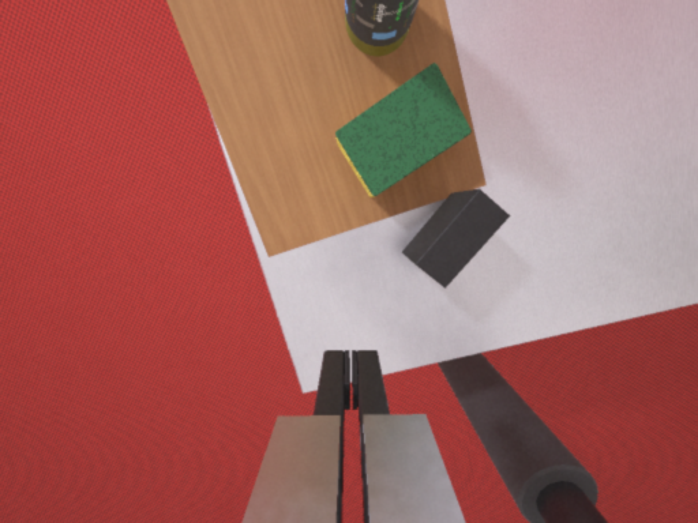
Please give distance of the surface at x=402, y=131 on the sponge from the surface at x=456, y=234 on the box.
~92 mm

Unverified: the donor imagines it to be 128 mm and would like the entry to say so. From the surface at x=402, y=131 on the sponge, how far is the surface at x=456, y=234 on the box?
~92 mm

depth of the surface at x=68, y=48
About 838 mm from the camera.

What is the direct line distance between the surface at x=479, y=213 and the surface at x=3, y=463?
It's about 2026 mm.

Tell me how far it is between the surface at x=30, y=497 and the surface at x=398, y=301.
It's about 1961 mm.

